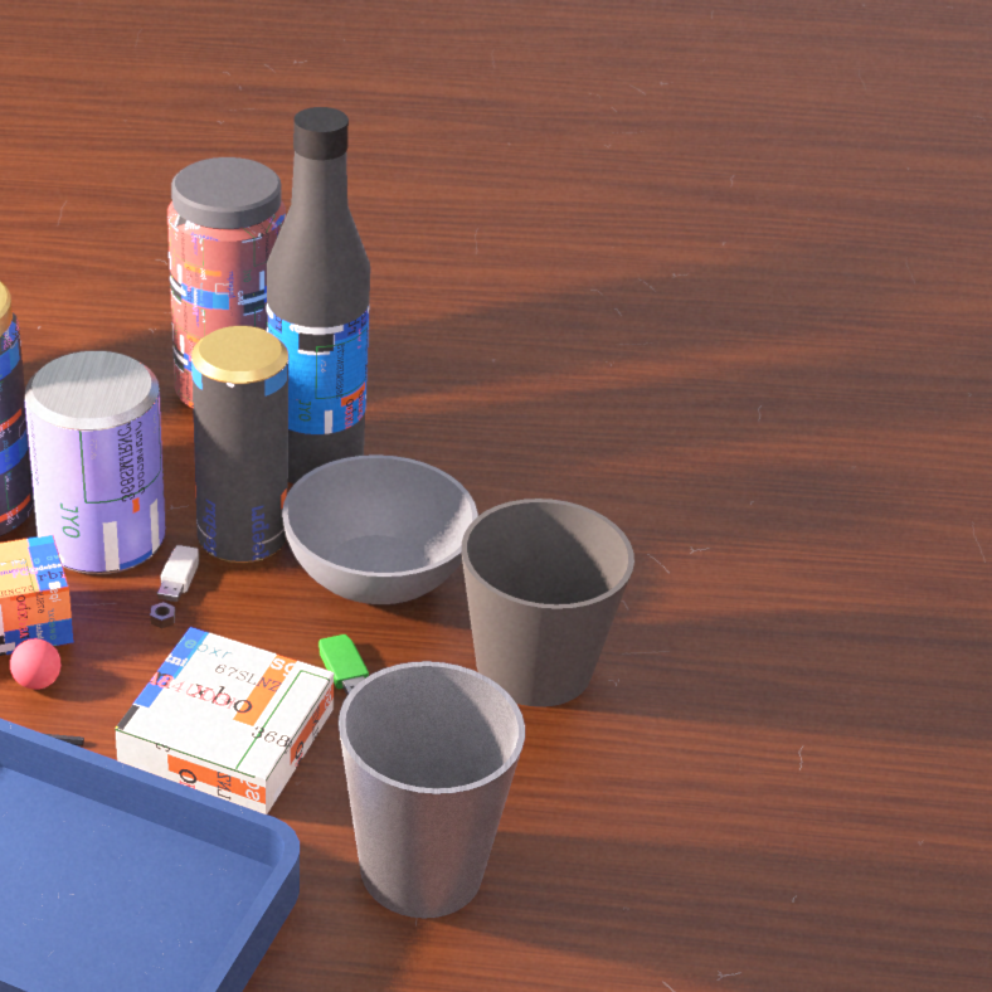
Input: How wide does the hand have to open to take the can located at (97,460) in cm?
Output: Roughly 7.2 cm
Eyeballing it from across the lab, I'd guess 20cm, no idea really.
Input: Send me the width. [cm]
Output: Roughly 7.2 cm
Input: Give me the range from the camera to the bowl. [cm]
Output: Roughly 112.5 cm
